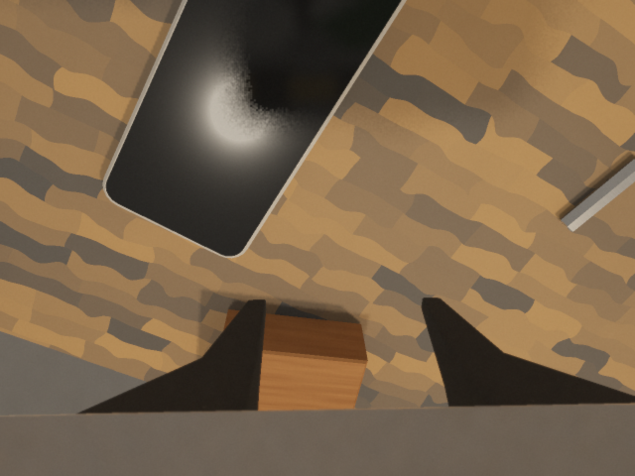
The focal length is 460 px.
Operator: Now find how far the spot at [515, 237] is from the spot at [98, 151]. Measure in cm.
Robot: 21.8 cm
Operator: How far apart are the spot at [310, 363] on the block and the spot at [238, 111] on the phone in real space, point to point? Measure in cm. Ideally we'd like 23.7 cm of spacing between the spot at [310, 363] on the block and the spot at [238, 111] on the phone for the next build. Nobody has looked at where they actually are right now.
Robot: 13.2 cm
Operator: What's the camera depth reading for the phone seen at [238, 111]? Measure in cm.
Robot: 20.6 cm
